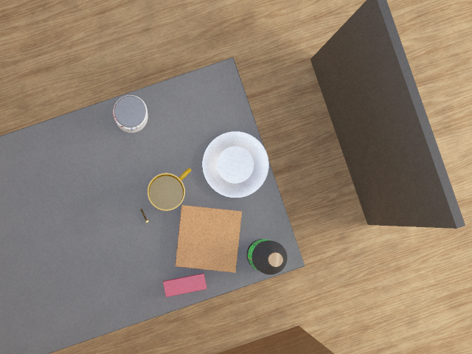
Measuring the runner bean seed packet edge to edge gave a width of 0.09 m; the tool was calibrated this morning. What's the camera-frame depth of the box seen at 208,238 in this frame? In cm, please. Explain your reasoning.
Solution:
Actual size ≈ 14.2 cm
Edges: (179, 235), (238, 242)
Size in the image = sqrt((238 - 179)^2 + (242 - 235)^2) = 59 px
Focal length ≈ 1070 px
Depth = focal length * actual size / size in the image = 1070 * 14.2 / 59 = 257.5 cm
